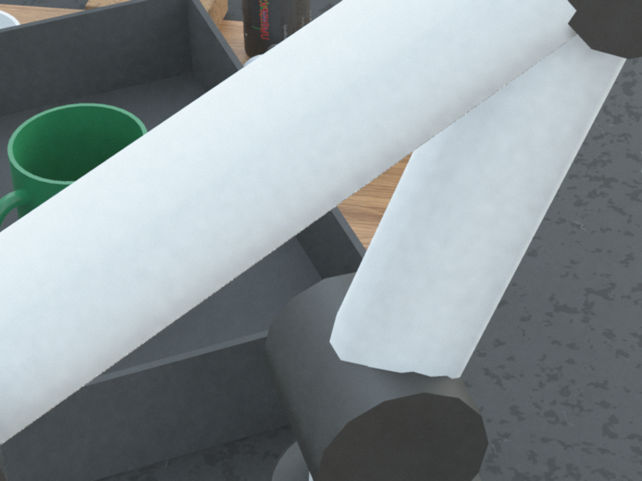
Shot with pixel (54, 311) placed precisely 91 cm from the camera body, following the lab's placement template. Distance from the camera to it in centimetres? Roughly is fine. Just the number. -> 91
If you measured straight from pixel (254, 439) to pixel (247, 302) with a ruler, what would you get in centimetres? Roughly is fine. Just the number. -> 16
